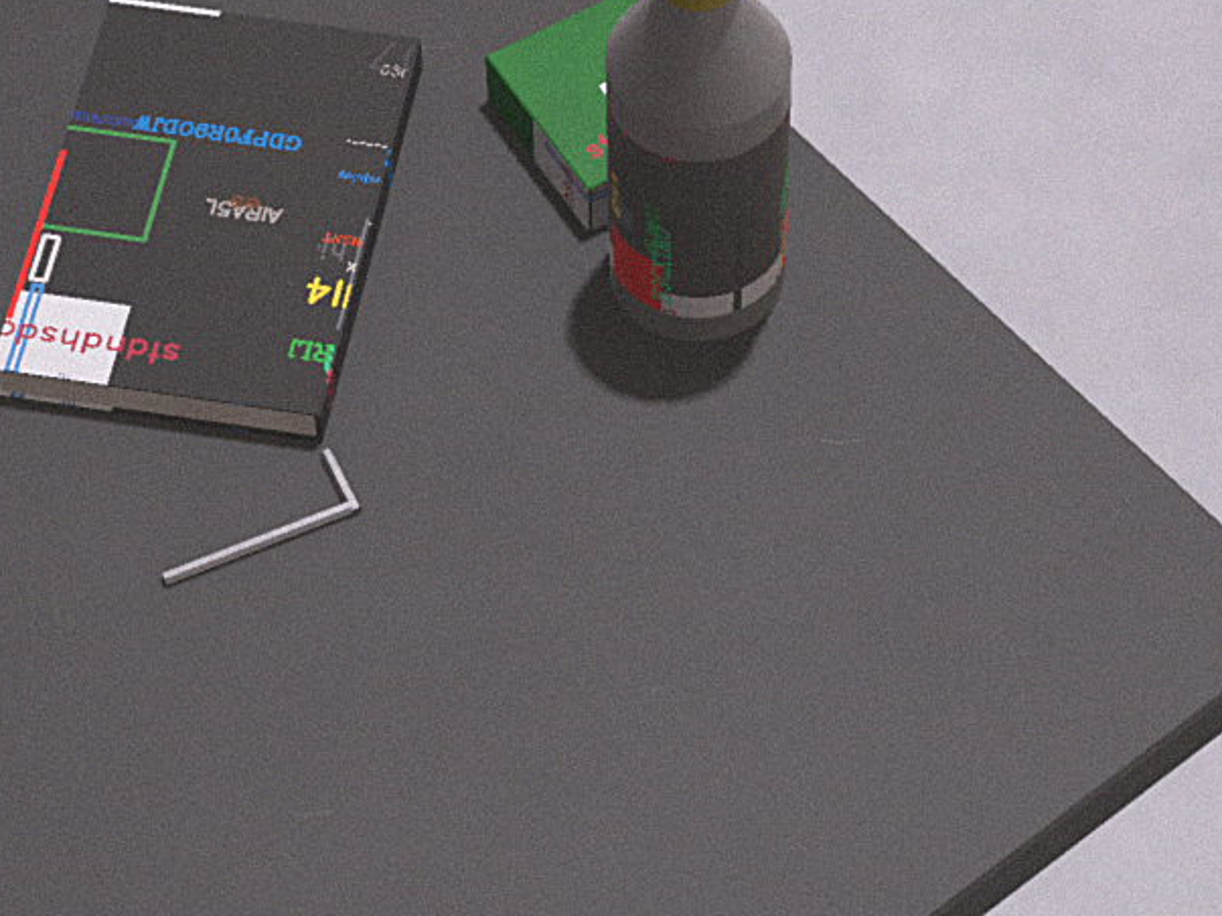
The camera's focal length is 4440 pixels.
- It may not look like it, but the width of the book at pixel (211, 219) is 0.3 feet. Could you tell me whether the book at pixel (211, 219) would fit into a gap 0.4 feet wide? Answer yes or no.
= Yes.
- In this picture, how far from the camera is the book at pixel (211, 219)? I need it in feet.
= 4
